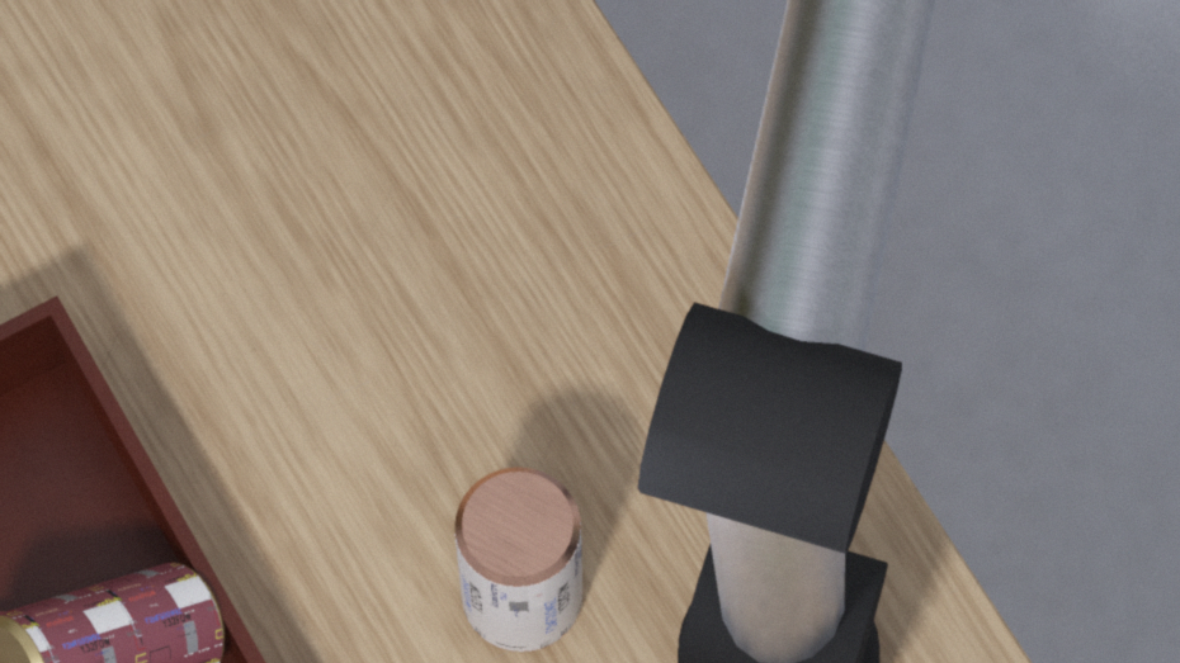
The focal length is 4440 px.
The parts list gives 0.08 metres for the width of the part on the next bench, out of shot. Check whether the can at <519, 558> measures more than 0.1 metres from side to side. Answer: Nope
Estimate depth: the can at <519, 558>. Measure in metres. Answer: Roughly 2.31 metres
